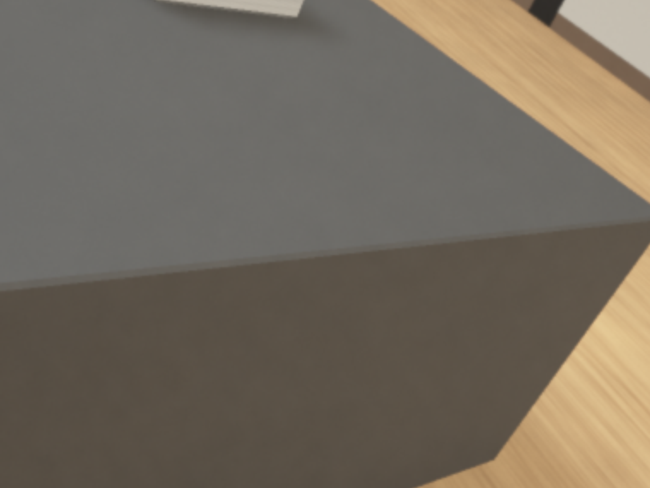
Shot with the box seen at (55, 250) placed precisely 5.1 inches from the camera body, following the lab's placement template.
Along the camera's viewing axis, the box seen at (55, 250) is 5.1 inches out.
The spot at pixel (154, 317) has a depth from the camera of 5.6 inches.
